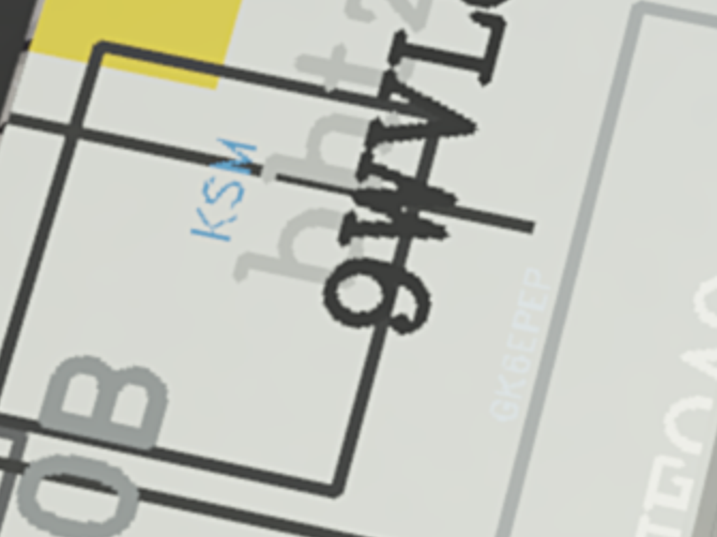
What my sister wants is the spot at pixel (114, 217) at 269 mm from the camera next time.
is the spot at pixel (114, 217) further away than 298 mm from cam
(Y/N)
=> Y
